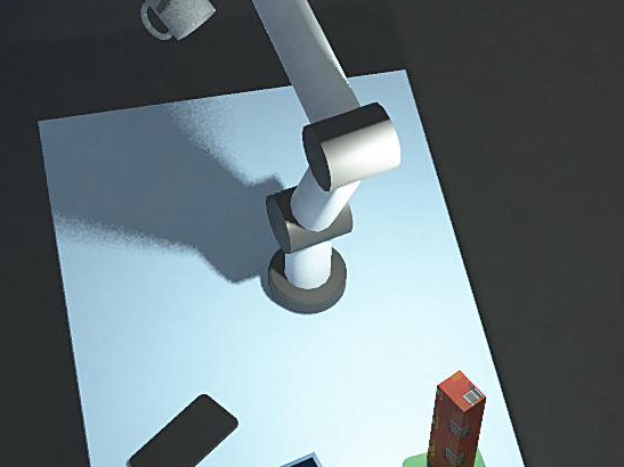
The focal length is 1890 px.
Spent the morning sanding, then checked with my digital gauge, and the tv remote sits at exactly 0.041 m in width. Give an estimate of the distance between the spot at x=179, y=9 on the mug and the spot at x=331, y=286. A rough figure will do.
roughly 0.5 m
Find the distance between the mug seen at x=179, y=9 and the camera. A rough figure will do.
roughly 3.1 m
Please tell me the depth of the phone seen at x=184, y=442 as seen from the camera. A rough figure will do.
roughly 2.7 m
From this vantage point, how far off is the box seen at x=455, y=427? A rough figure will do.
roughly 2.3 m
